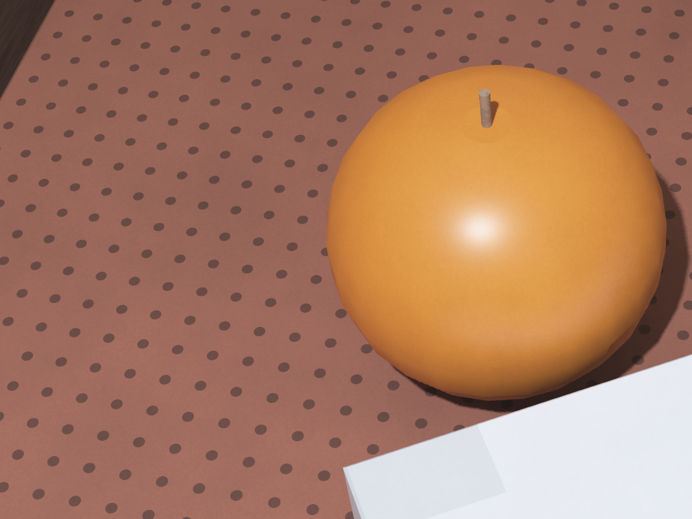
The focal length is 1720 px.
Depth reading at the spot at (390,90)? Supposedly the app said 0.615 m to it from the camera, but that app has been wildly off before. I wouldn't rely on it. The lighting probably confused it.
0.511 m
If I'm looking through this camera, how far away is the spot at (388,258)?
0.392 m
